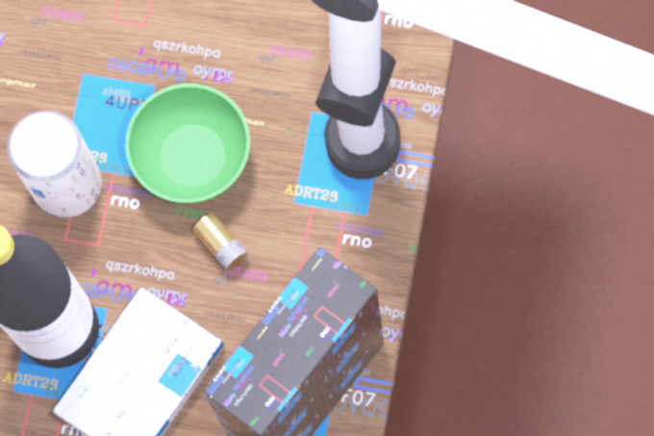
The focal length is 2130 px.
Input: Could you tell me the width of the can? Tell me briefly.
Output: Around 6 centimetres, I'd say.
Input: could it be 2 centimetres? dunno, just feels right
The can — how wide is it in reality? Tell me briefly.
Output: 6 centimetres or so.
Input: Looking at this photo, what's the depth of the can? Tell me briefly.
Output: Estimated at 188 centimetres.
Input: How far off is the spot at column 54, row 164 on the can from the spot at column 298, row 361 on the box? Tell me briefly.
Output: 31 centimetres
